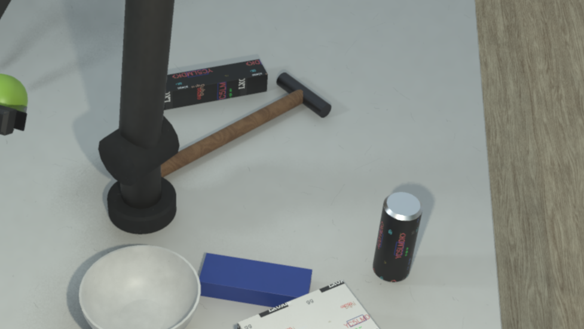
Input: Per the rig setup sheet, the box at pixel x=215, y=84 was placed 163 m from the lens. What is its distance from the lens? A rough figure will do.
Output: Roughly 163 centimeters. The 163 m figure must have the wrong number or unit.
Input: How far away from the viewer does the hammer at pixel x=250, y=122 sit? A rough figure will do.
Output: 159 centimeters.
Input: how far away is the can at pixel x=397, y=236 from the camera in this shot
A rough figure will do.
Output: 132 centimeters.
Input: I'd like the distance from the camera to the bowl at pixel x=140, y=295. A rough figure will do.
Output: 133 centimeters.
